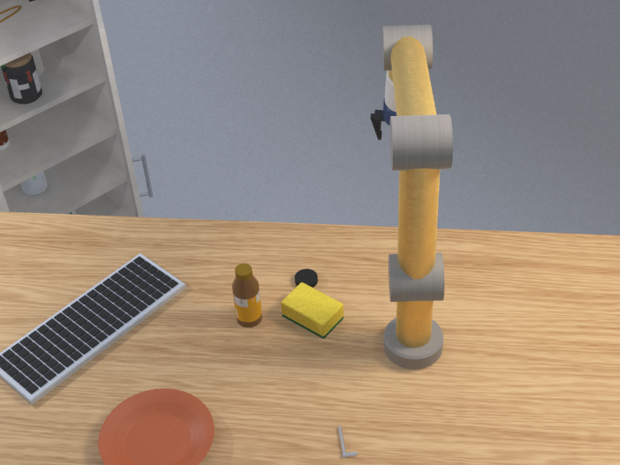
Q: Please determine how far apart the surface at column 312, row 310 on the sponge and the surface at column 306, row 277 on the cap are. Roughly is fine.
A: The distance is about 0.1 m.
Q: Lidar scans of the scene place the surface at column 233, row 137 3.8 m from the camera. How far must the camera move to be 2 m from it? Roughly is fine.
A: Going by the figure you gave, it's 1.8 m.
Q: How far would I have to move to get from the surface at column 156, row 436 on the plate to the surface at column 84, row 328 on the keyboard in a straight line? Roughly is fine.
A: Straight line: 0.3 m.
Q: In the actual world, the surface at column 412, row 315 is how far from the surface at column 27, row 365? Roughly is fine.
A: I get 0.7 m.
